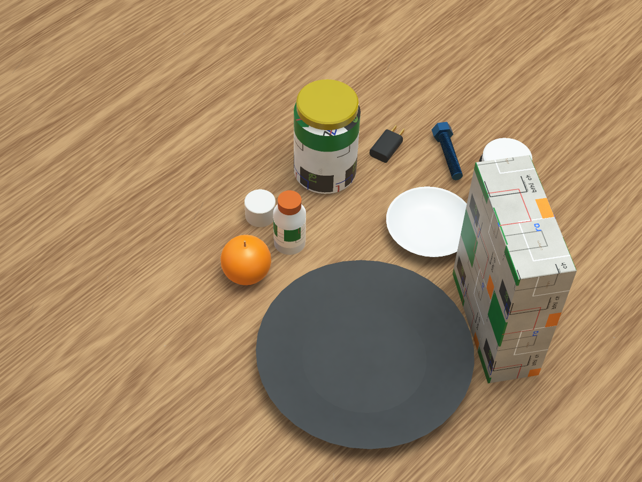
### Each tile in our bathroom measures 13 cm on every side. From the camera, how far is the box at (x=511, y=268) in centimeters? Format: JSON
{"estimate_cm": 114.5}

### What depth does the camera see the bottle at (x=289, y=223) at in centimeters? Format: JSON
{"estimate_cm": 136.4}

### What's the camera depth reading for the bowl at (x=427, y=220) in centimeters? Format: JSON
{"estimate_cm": 144.8}

